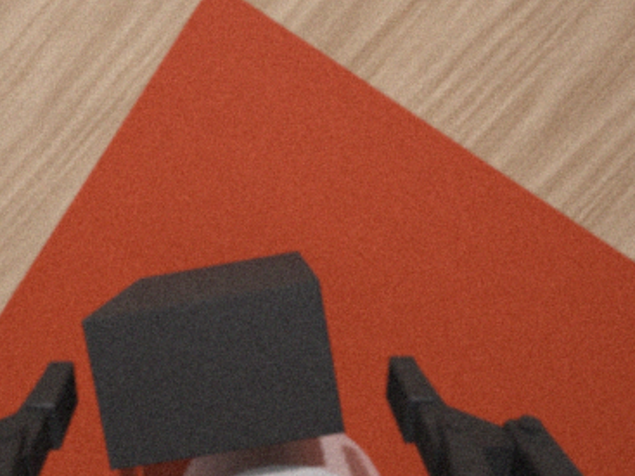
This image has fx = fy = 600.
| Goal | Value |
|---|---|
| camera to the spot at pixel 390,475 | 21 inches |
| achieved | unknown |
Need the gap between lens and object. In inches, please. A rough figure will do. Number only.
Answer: 10
